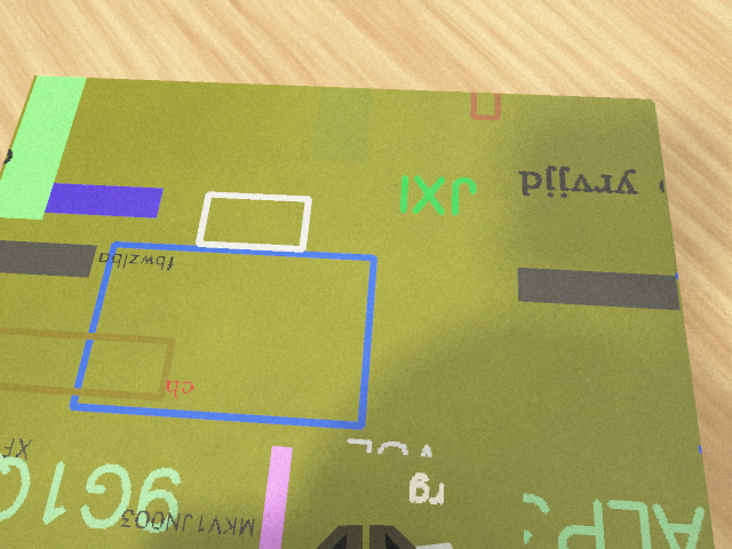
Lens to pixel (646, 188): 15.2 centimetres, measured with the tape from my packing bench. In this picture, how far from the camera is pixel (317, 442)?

Approx. 13 centimetres

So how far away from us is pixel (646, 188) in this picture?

15.2 centimetres

